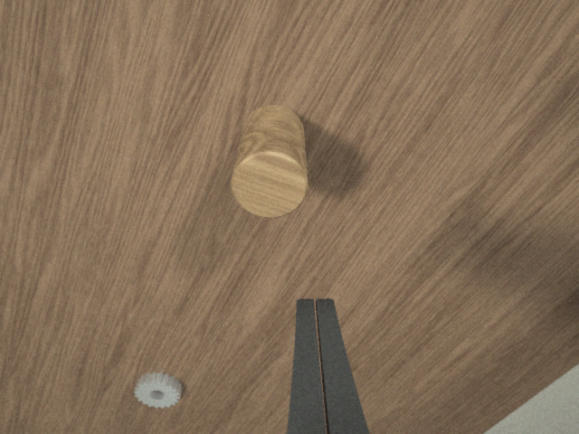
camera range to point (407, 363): 0.43 m
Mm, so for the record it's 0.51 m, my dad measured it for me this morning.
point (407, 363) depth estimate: 0.51 m
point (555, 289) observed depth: 0.44 m
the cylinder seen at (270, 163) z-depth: 0.27 m
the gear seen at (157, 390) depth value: 0.52 m
